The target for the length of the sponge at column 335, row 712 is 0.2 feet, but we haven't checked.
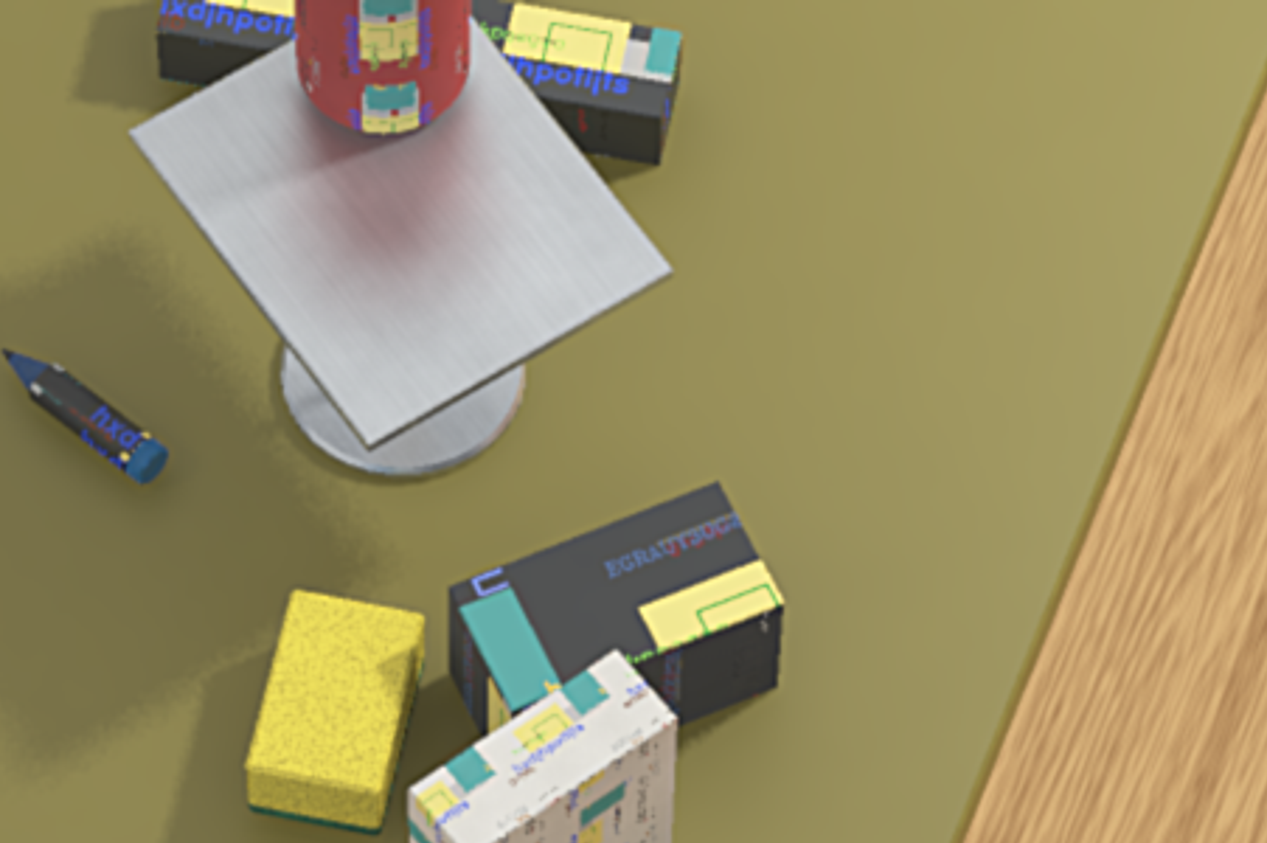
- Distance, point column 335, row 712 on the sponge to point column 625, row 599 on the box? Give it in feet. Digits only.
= 0.4
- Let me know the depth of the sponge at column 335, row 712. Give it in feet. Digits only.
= 9.6
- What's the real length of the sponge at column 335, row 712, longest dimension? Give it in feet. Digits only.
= 0.3
